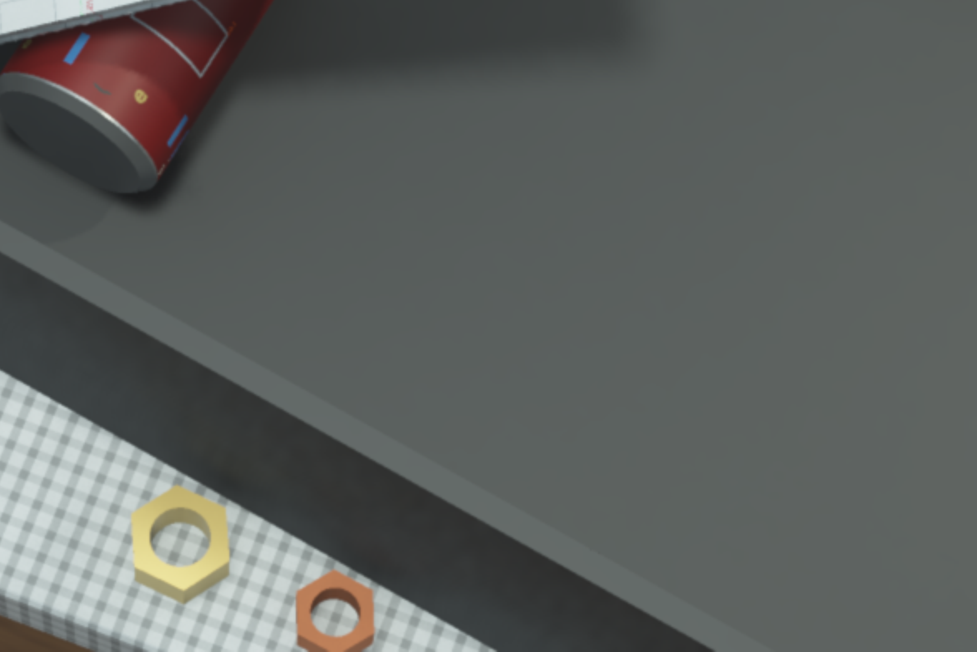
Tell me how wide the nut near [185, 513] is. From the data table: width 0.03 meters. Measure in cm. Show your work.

Physical size: about 3.0 cm (from the question)
No estimate is needed, so the answer is 3.0 cm.
